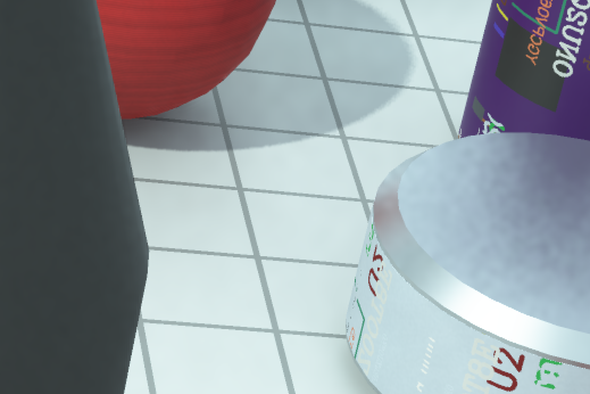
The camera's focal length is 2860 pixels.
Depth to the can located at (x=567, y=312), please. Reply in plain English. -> Depth: 52.9 cm.
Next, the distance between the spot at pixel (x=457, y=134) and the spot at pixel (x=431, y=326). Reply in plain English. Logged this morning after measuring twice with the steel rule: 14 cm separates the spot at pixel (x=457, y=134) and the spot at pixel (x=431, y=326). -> It's 14 cm.
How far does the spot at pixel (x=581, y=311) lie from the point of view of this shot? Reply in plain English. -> Depth: 56.7 cm.
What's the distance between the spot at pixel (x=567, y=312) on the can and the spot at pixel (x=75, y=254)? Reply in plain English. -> Straight line: 26.1 cm.
